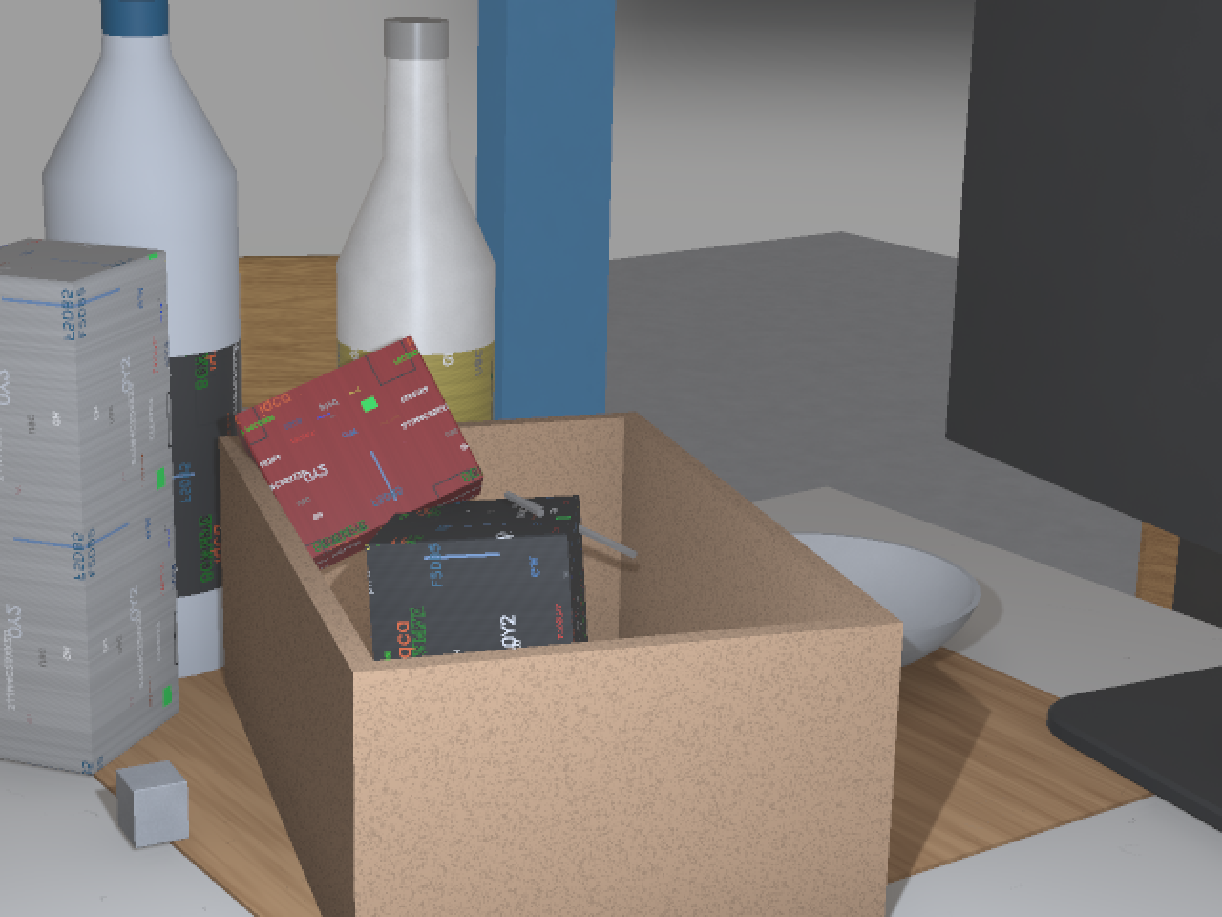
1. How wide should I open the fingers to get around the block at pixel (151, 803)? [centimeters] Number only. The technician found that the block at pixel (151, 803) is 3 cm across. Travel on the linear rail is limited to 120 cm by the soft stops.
3
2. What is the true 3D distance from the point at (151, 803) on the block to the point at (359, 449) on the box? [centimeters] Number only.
20
